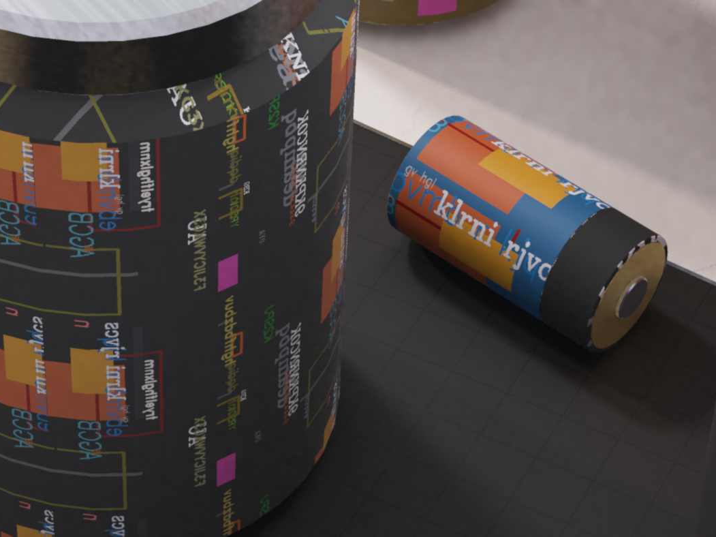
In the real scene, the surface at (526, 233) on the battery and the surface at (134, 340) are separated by 106mm, point to point.
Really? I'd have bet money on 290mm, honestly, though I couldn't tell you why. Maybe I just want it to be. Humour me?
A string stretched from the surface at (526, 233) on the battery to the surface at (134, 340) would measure 106mm.
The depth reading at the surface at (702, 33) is 647mm.
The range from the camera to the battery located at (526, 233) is 572mm.
